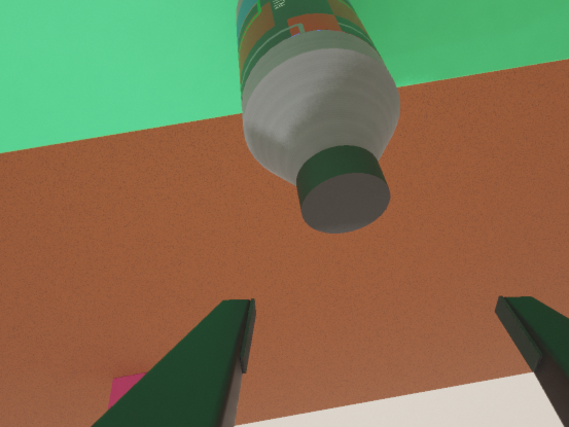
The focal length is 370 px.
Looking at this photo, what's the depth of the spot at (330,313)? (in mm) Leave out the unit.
2142
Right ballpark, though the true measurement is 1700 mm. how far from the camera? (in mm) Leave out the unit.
1700
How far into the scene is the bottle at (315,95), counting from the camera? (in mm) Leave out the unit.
98
